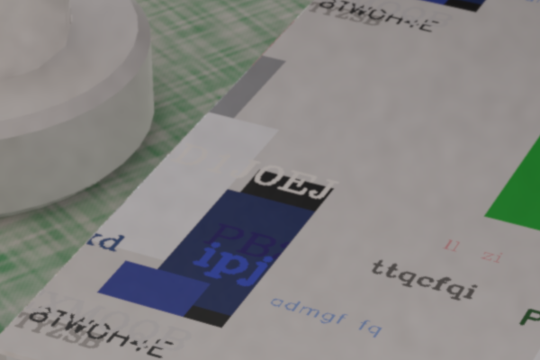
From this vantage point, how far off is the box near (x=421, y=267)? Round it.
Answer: 57 centimetres
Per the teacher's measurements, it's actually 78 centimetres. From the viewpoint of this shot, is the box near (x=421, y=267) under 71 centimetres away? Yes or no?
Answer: no
